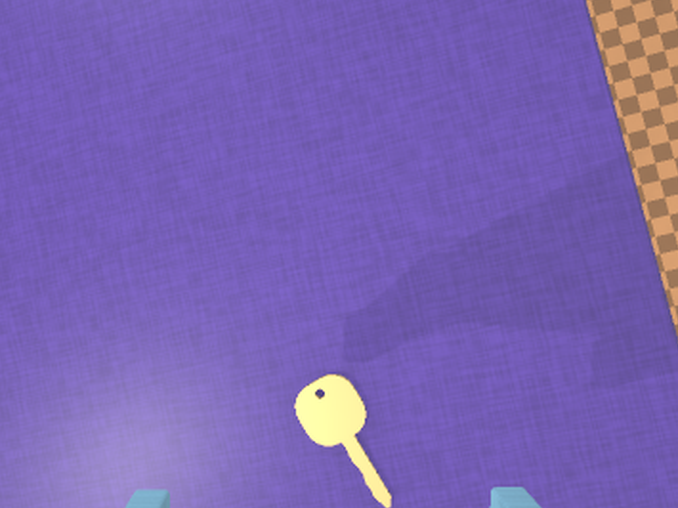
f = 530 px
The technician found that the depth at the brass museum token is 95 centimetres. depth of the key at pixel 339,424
21.3 centimetres
